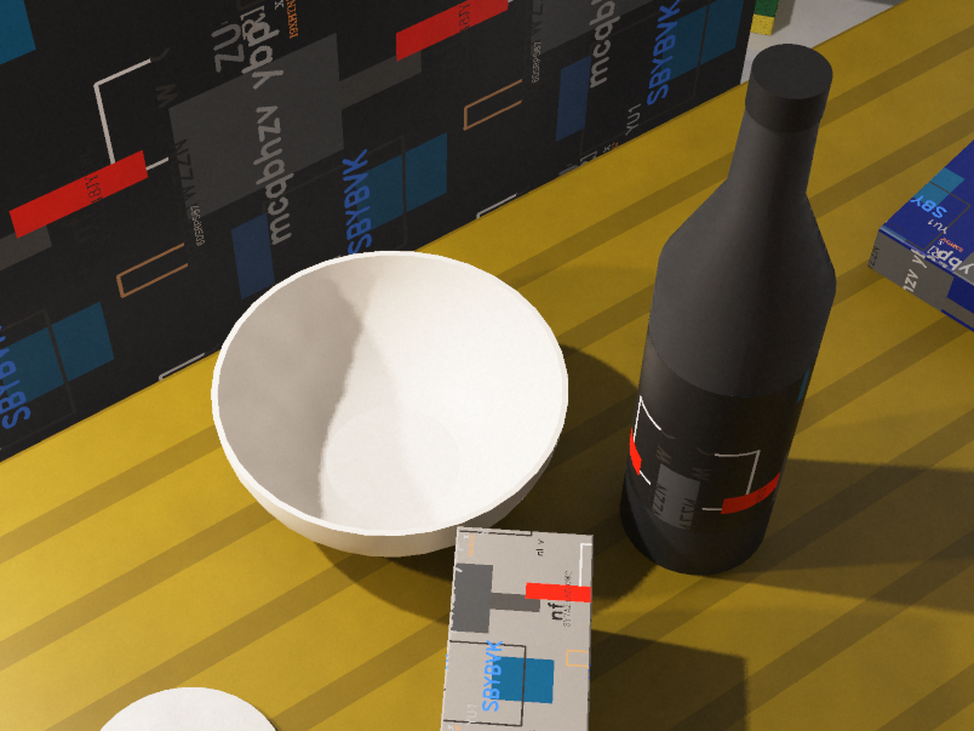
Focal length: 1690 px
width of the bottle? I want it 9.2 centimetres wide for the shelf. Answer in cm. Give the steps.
Distance from the camera ≈ 71.3 cm
Edges: (655, 284), (822, 332)
Apparent size = √((822 - 655)² + (332 - 284)²) = 174 px
Actual size = distance from the camera × apparent size / focal length = 71.3 × 174 / 1690 = 7.3 cm
